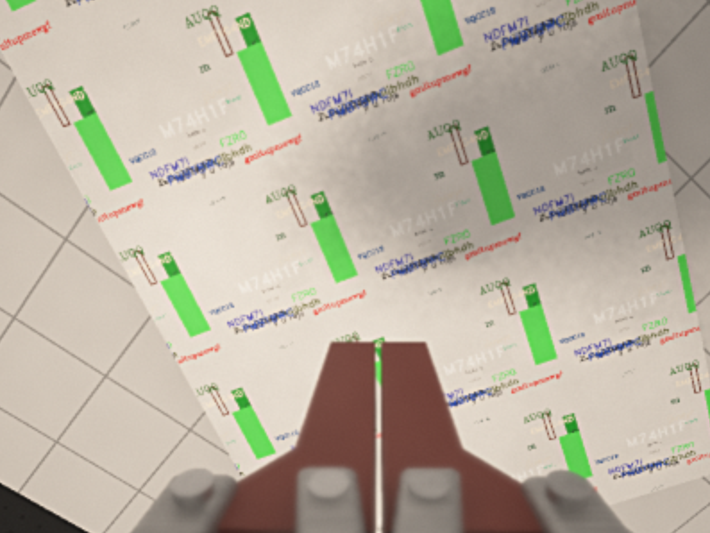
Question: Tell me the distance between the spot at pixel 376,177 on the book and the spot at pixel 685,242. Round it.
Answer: 11 centimeters

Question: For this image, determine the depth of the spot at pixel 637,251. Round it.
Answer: 16 centimeters

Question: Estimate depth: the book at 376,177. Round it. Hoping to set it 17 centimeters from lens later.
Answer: 16 centimeters

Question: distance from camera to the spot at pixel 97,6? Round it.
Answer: 14 centimeters

